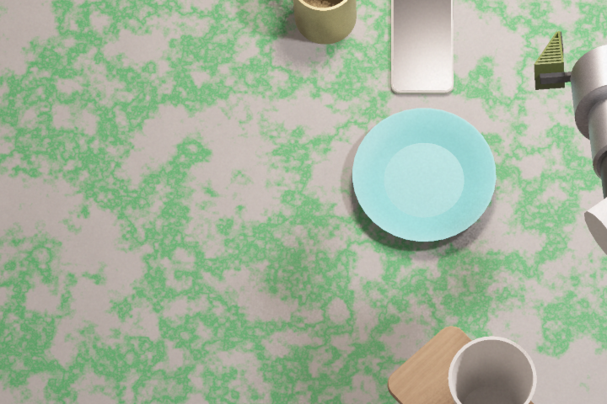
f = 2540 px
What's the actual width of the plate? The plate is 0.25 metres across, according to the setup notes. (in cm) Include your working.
Physical span = 25.0 cm (from the question)
Answer: 25.0 cm
